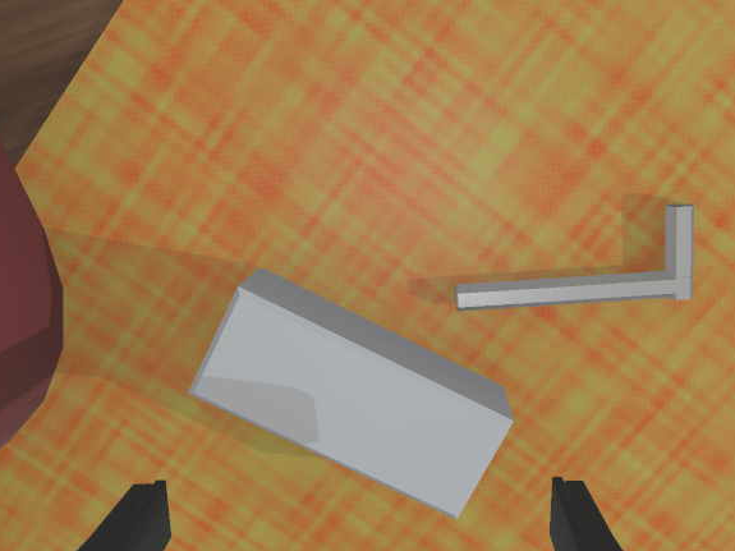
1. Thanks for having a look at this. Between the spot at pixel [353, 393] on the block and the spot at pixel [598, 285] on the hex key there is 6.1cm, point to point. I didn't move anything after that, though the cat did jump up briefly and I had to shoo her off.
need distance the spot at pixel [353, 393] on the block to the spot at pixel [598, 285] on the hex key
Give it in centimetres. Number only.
6.1
